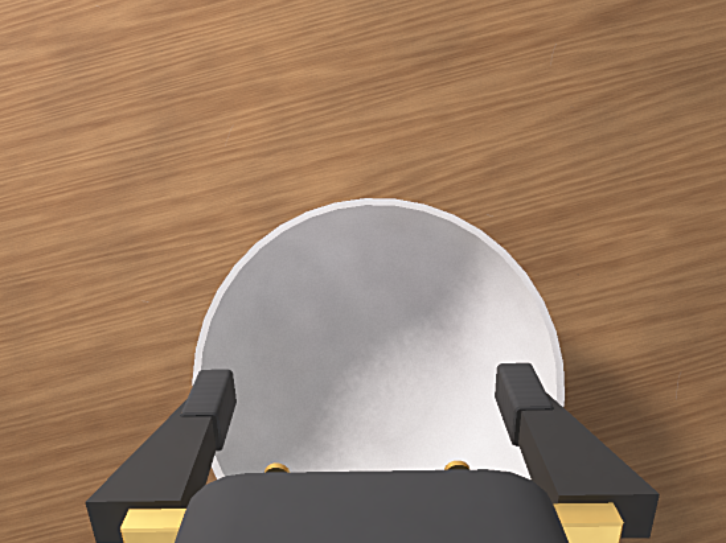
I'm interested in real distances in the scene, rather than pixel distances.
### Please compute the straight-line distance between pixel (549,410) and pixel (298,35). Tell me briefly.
25cm or so.

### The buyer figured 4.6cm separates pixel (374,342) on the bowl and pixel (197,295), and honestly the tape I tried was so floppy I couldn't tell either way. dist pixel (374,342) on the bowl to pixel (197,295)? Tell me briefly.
Just about 9cm.

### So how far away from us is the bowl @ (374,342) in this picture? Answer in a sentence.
It's 27.6cm away.

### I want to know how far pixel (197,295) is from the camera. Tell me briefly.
About 28.8cm from the camera.

